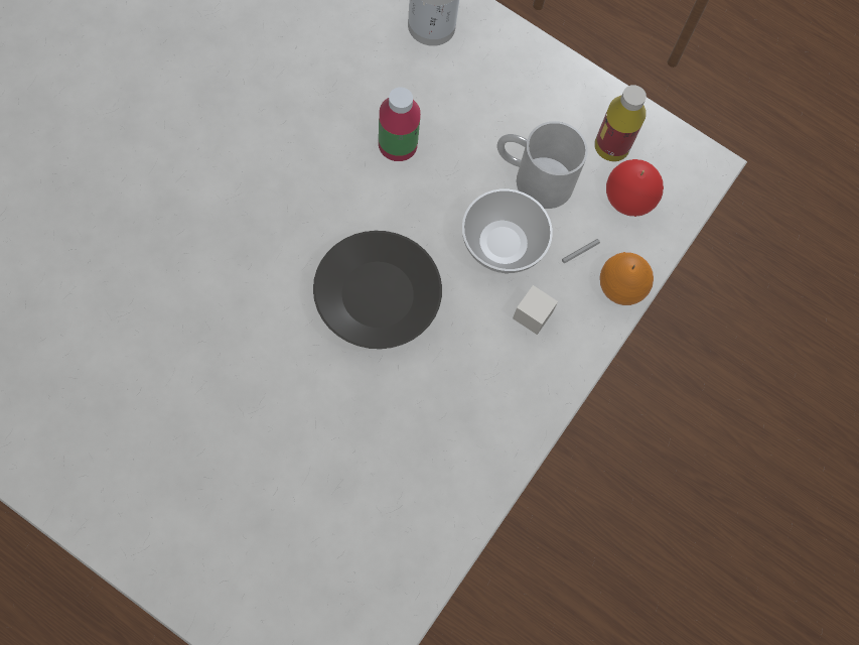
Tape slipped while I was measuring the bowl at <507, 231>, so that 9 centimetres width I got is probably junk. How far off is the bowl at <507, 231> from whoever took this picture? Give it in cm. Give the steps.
Actual size: about 11.6 cm
Endpoints: (462, 231), (552, 231)
Apparent size = 552 - 462 = 90 px
Focal length: about 1010 px
Depth = focal length * actual size / apparent size = 1010 * 11.6 / 90 = 130.2 cm
